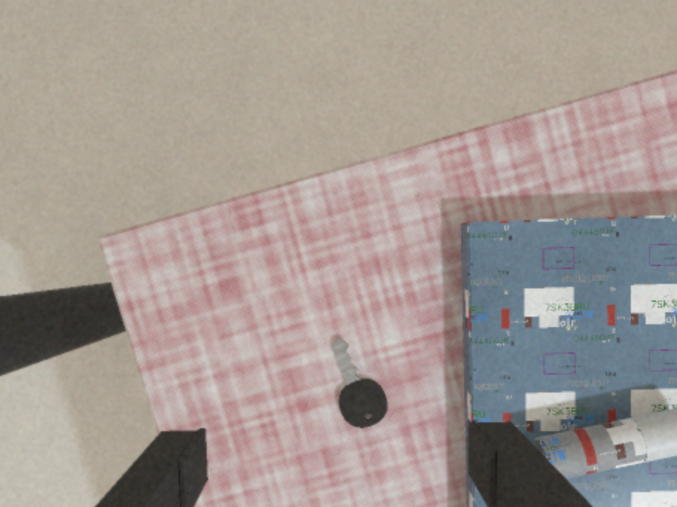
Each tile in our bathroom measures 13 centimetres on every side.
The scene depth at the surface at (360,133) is 121.2 centimetres.
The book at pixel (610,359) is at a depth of 29.6 centimetres.
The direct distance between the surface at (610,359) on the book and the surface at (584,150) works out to 10.5 centimetres.
